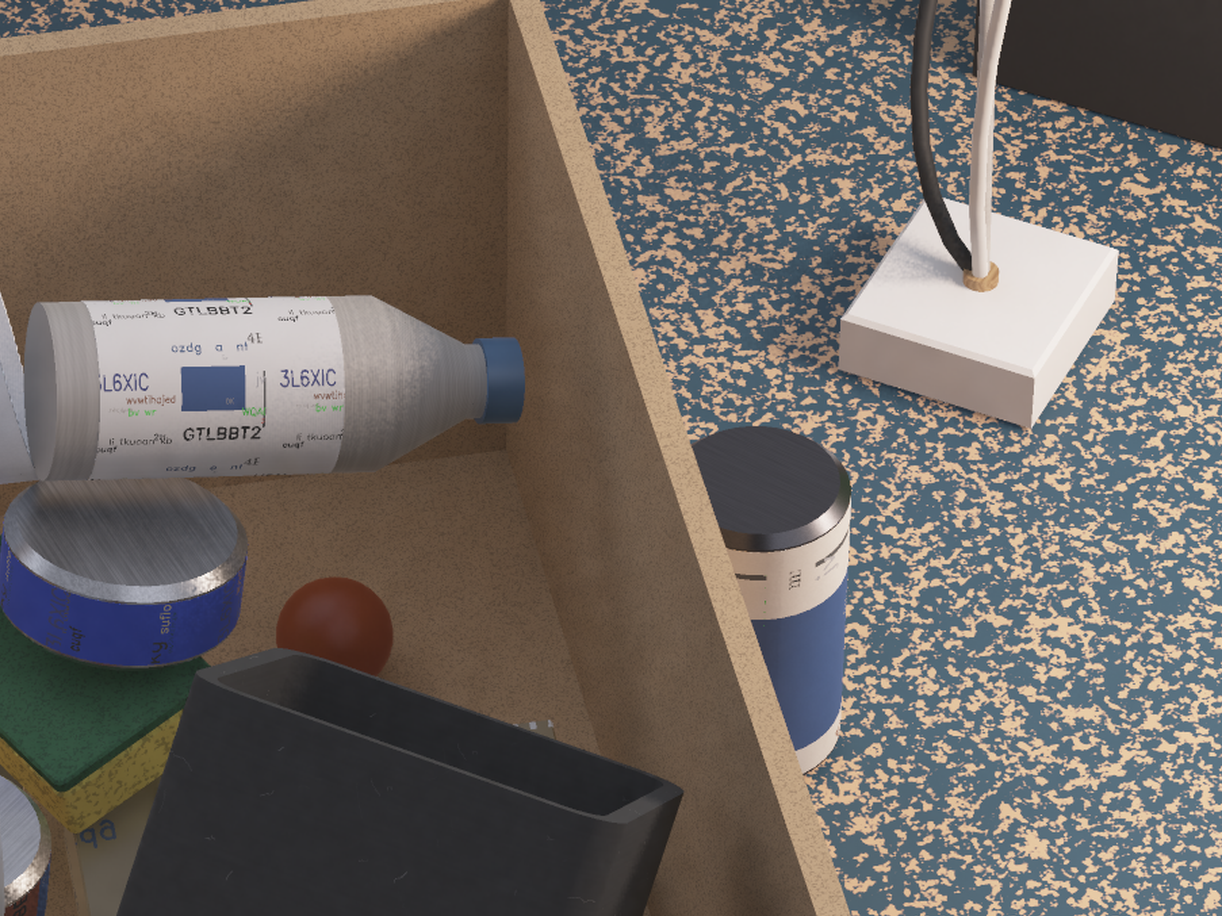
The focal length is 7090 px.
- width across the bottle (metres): 0.06
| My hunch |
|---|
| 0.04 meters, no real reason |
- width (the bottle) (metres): 0.06
